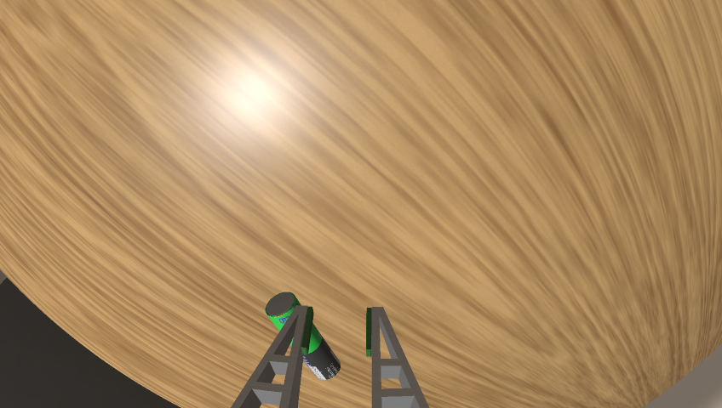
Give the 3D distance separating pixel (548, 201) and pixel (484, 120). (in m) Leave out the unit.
0.056
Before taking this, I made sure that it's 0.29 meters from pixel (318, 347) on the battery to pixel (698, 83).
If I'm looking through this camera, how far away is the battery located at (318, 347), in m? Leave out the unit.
0.185
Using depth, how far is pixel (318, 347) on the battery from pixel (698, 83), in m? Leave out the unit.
0.29
